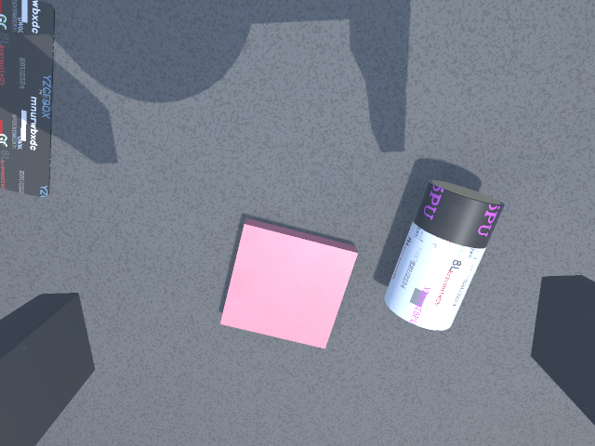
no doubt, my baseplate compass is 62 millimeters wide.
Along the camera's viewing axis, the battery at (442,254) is 167 millimeters out.
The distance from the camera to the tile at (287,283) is 197 millimeters.
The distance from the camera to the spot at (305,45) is 172 millimeters.
